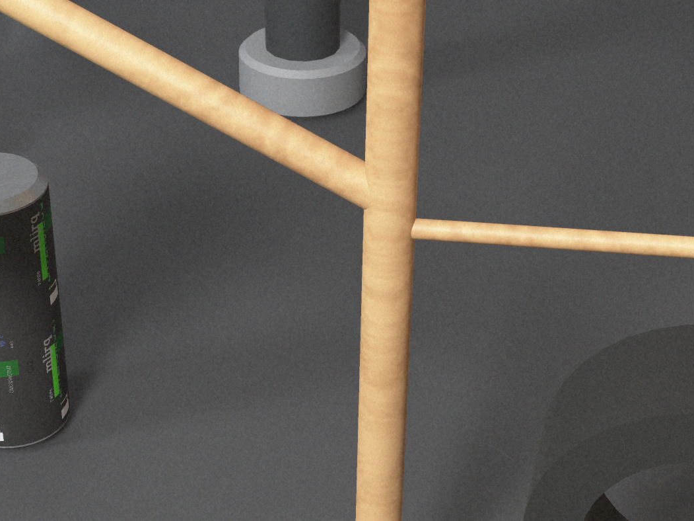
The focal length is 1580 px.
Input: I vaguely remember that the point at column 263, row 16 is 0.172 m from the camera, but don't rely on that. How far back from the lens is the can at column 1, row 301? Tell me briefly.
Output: It's roughly 0.692 m from the lens.
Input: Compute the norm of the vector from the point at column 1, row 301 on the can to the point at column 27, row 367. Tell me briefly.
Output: It's about 0.039 m.
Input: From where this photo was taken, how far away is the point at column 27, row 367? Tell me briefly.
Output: I'd say 0.715 m.
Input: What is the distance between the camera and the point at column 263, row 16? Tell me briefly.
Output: About 1.17 m from the camera.
